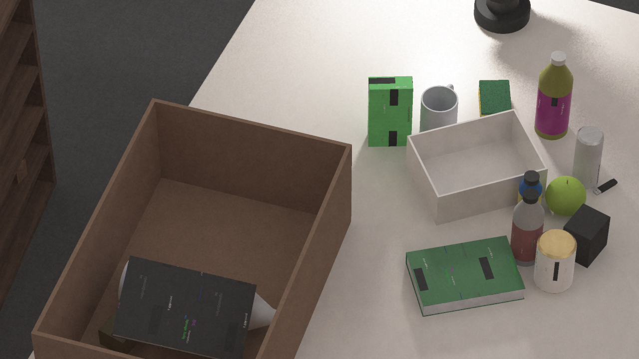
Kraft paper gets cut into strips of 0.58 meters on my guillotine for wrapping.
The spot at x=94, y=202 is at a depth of 5.4 meters.
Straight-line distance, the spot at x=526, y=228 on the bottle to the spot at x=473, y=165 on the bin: 0.29 meters.
